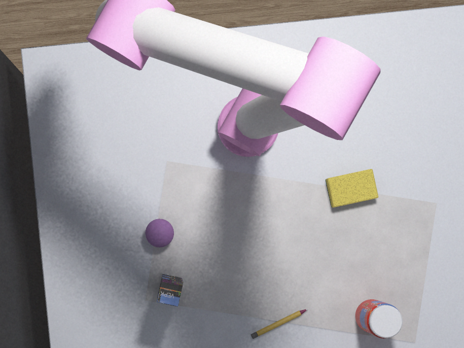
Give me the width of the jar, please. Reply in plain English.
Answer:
The true width of the jar is 0.06 meters.
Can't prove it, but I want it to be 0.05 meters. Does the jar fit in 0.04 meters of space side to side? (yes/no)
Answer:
No
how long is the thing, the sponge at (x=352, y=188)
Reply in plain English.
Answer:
The overall length of the sponge at (x=352, y=188) works out to 0.09 meters.
